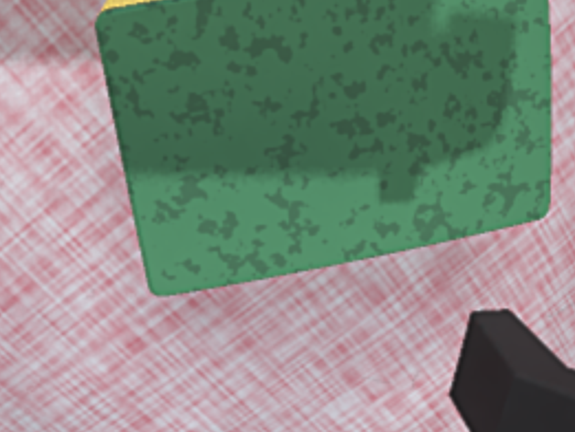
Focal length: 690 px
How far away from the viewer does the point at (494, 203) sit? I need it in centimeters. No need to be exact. 15 centimetres
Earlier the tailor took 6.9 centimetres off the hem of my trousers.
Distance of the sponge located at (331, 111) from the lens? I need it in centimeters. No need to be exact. 14 centimetres
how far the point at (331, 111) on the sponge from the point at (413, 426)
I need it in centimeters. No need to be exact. 13 centimetres
